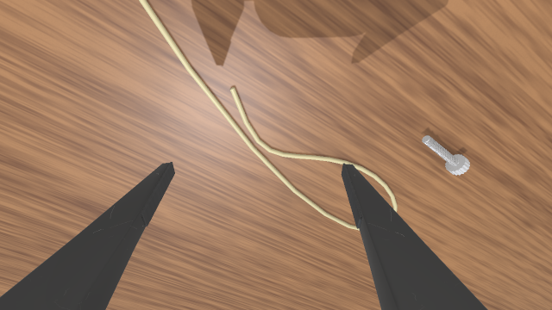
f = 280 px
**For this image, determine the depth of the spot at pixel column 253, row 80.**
6.9 in

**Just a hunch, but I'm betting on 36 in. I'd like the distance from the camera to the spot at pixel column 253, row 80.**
6.9 in

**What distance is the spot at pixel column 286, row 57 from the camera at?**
6.6 in

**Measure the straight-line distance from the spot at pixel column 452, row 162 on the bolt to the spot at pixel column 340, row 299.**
7.7 in

